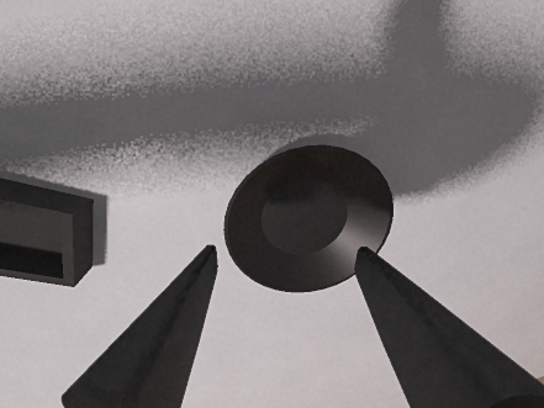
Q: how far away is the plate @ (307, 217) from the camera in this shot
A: Around 21.1 cm
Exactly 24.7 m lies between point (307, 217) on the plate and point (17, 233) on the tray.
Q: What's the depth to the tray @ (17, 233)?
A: Around 19.1 cm
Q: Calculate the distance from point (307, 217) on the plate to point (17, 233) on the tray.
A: I think there's been a mix-up: it looks like 24.7 cm, not 24.7 m.
